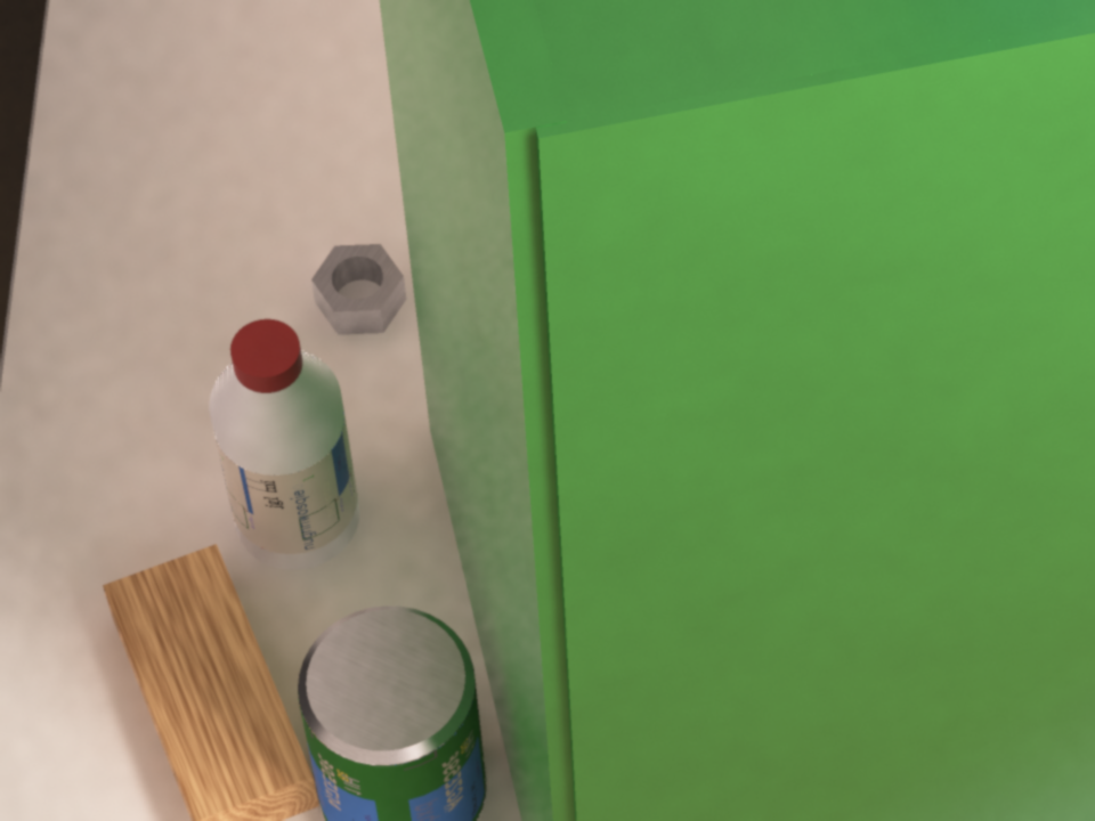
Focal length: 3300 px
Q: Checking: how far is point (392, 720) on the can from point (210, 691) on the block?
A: Around 0.13 m
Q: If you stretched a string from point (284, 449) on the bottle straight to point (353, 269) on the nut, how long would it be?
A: Around 0.18 m
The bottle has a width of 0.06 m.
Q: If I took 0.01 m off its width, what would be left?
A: 0.05 m
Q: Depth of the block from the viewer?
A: Around 1.54 m
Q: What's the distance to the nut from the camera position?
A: Around 1.69 m
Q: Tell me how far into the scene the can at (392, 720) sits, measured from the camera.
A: Around 1.44 m
